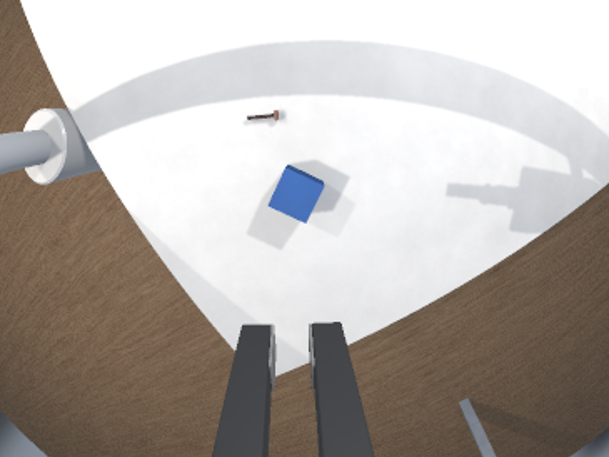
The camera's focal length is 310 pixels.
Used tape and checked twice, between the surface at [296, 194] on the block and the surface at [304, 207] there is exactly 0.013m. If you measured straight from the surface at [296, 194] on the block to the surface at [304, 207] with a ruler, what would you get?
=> 0.013m
